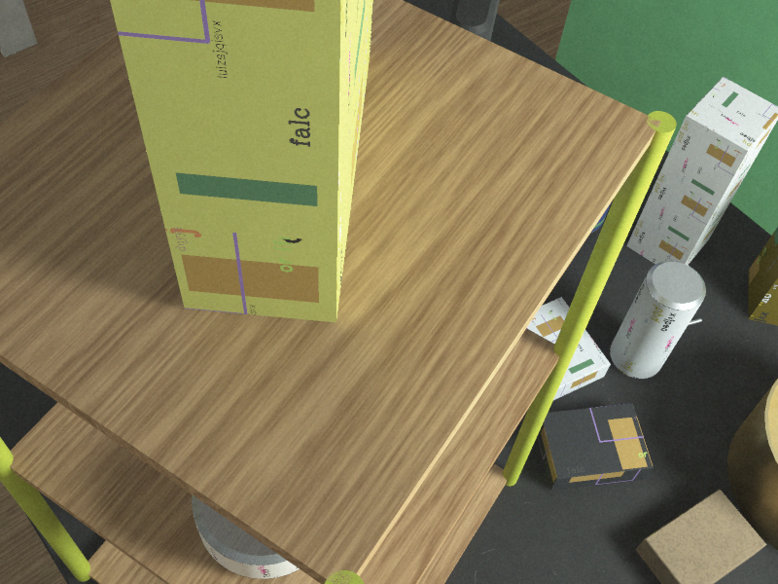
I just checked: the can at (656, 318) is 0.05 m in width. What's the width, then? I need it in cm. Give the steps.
Actual size = 5.0 cm, as given
No estimate is needed, so the answer is 5.0 cm.
